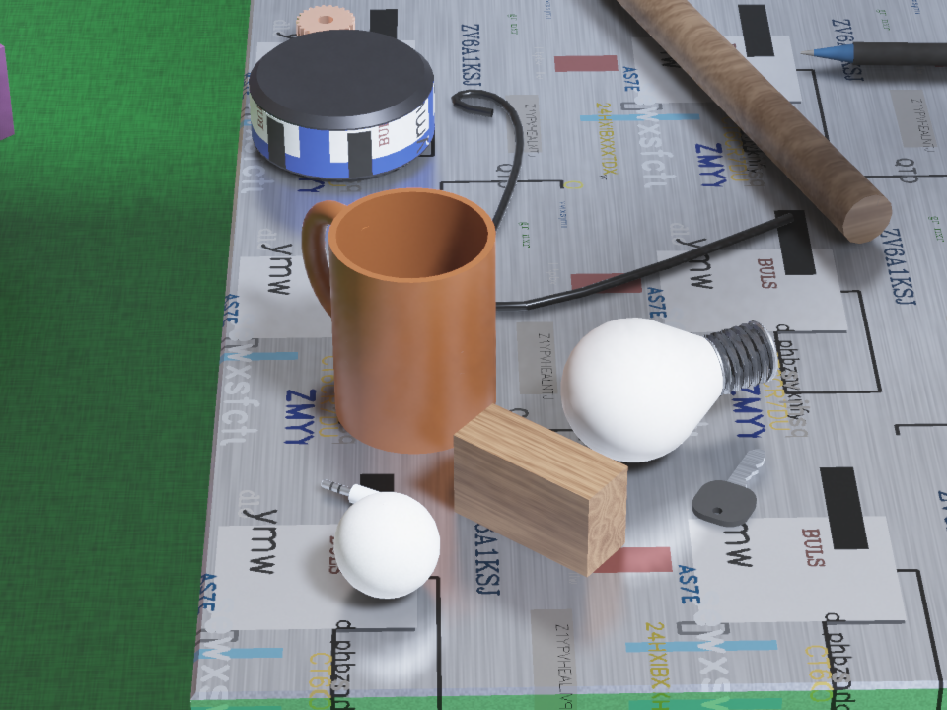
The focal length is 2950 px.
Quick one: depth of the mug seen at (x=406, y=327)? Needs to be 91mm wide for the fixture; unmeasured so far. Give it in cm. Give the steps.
Physical size ≈ 6.6 cm
Edges: (332, 334), (496, 307)
Size in the image = √((496 − 332)² + (334 − 307)²) = 166 px
Depth = focal length × physical size ÷ size in the image = 2950 × 6.6 ÷ 166 = 117.3 cm
